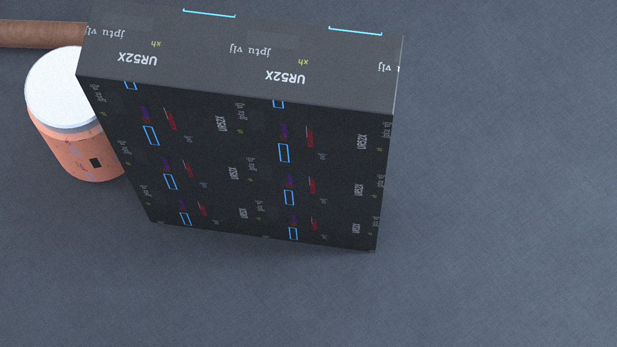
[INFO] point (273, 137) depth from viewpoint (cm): 69
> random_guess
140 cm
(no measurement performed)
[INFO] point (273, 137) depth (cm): 69
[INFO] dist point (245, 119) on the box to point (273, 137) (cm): 2.9
